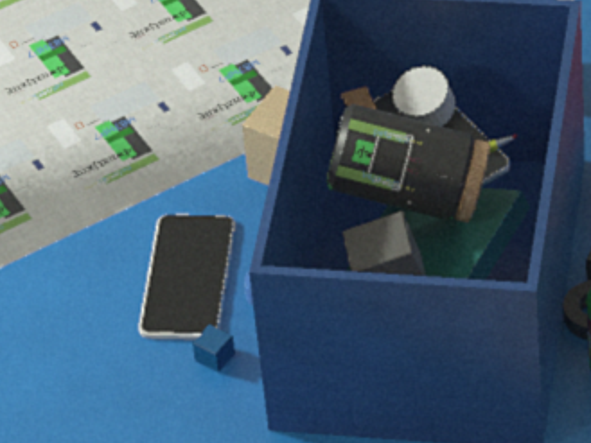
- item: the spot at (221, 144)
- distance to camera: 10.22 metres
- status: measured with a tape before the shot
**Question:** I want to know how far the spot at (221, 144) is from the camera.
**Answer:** 10.22 metres

